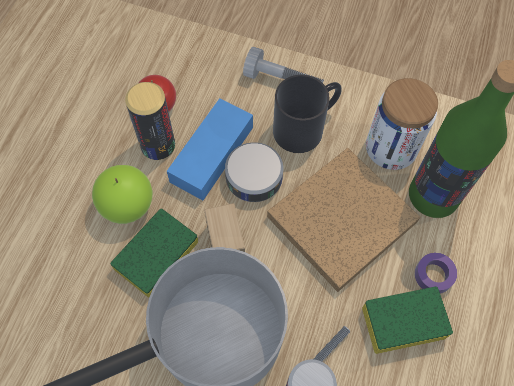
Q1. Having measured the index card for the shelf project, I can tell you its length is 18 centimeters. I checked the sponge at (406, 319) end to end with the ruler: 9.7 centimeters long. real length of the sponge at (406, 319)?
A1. 9.7 centimeters

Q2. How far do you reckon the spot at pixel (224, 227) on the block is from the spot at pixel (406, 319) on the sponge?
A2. 24.9 centimeters

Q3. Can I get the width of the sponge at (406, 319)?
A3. 6.4 centimeters

